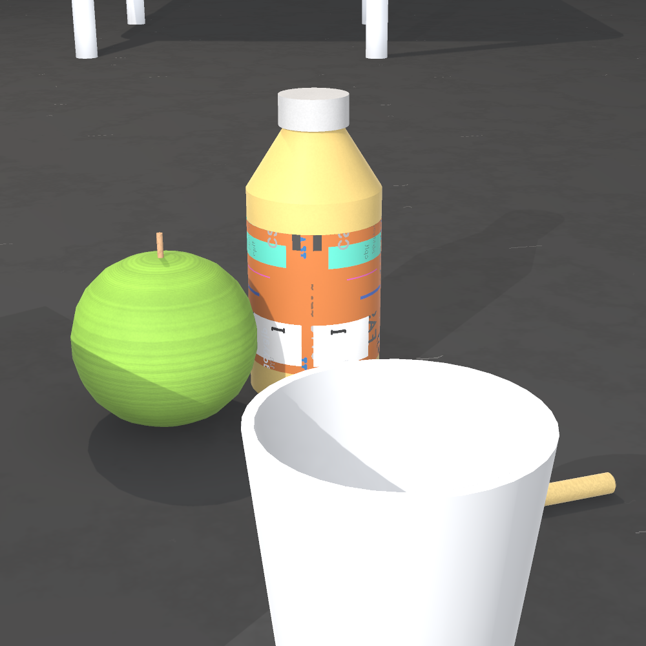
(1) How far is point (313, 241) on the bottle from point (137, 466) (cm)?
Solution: 11.6 cm.
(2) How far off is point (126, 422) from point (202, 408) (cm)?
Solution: 4.4 cm.
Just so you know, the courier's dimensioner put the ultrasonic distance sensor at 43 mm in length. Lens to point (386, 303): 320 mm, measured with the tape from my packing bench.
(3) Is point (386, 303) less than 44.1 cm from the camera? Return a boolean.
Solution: True
